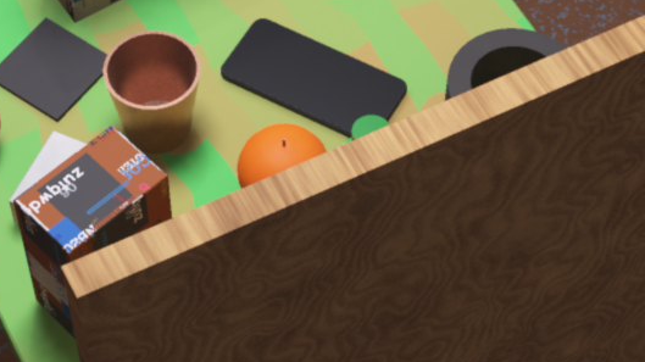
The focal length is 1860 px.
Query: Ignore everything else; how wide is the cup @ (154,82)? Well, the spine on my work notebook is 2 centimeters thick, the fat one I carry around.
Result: 7 centimeters
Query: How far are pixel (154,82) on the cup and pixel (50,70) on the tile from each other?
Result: 10 centimeters
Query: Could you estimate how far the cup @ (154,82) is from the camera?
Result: 157 centimeters
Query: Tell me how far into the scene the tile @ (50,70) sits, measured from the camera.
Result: 161 centimeters
